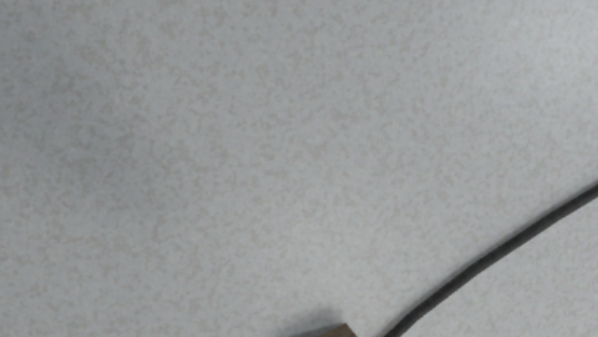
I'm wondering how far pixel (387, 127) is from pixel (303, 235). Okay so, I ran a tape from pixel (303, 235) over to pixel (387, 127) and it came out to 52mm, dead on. 52mm
